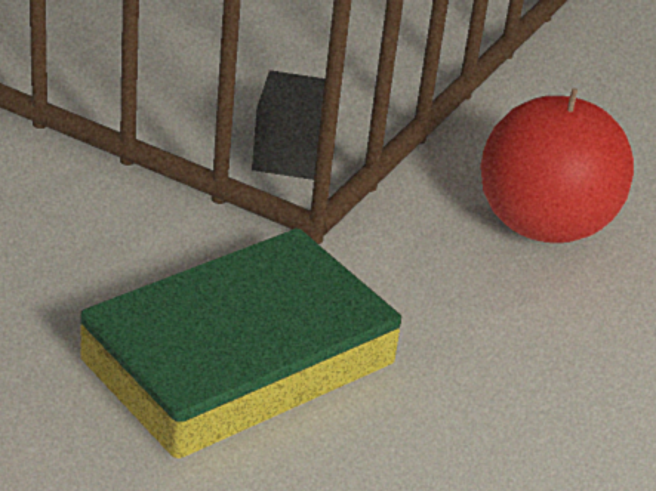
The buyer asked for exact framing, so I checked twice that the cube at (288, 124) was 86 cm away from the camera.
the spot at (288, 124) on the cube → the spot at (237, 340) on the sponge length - 18 cm
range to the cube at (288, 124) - 86 cm
